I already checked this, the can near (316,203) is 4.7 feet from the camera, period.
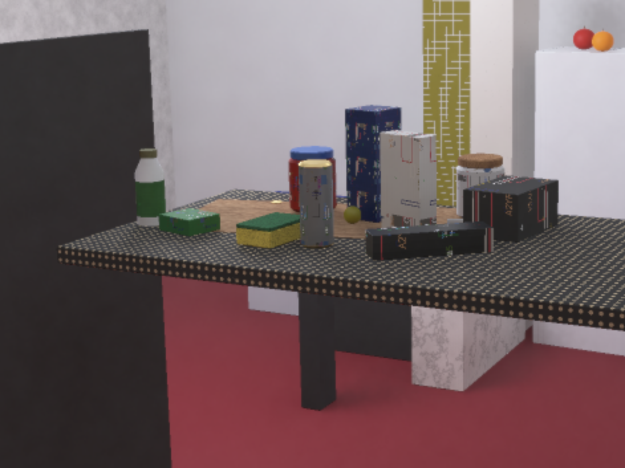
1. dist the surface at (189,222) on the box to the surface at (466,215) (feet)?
1.1
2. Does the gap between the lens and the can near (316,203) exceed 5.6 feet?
No.
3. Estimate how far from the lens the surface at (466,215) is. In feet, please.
4.9
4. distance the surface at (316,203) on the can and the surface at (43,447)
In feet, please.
2
